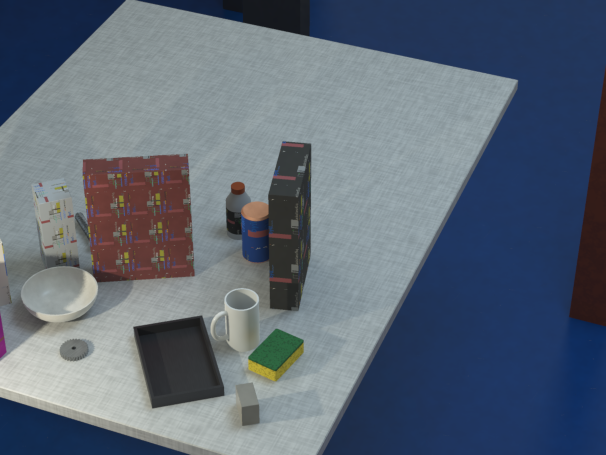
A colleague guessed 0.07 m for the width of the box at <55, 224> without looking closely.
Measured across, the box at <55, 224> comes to 0.08 m.
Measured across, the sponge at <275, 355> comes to 0.07 m.
